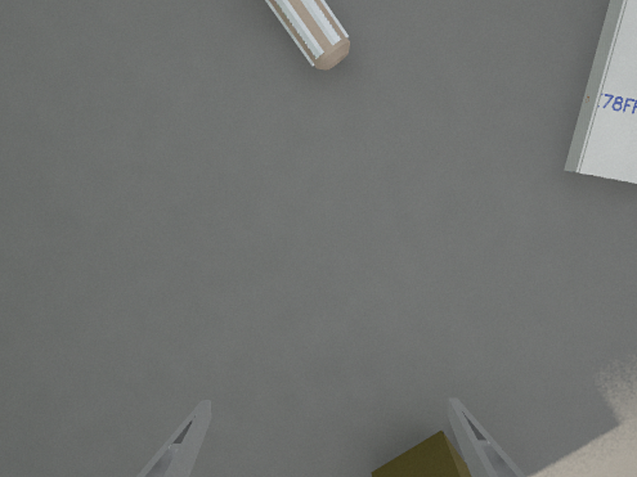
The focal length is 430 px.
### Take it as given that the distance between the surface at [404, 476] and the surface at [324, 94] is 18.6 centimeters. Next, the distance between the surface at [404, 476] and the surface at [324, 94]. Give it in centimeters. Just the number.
18.6

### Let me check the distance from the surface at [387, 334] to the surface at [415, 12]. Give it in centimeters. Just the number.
15

